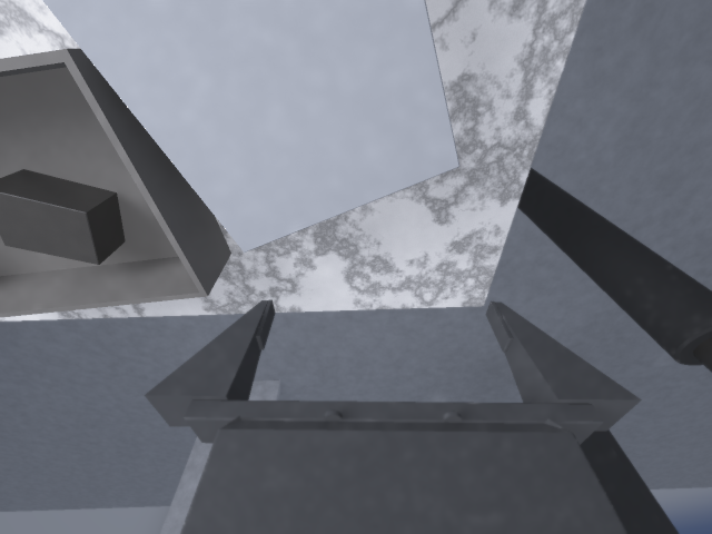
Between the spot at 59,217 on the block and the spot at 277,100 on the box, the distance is 0.198 m.
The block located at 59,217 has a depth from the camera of 0.223 m.
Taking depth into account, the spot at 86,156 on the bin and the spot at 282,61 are 0.194 m apart.
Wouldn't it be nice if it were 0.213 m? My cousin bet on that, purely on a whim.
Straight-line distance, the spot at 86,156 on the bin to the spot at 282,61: 0.194 m.
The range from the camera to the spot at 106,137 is 0.225 m.
